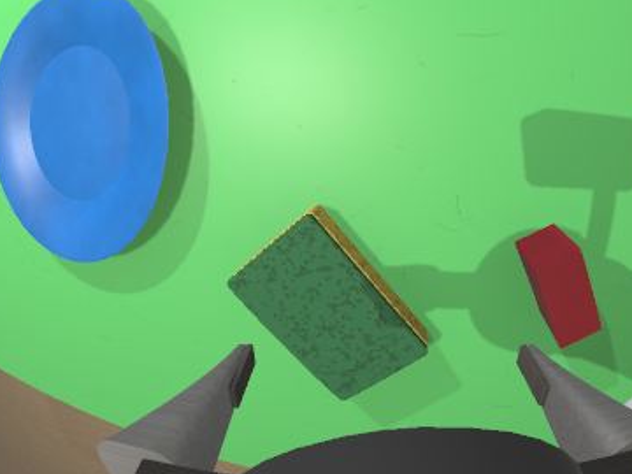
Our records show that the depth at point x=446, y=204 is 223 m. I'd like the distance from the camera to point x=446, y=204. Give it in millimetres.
That 223 m doesn't fit this picture. I'd estimate 223 mm.
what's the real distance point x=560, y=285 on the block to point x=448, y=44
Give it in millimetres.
About 146 mm.
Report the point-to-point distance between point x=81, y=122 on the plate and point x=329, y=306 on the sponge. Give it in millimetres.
About 226 mm.
